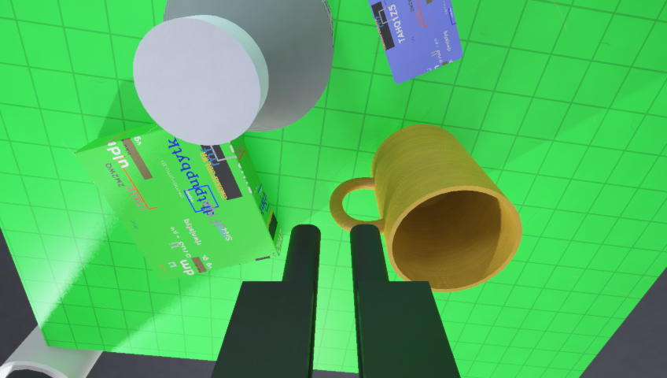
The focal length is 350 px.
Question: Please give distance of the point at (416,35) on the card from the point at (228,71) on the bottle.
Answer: 21.3 centimetres.

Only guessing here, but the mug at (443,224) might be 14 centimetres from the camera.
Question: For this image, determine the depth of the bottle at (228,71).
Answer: 8.2 centimetres.

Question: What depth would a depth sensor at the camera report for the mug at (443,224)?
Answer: 29.6 centimetres.

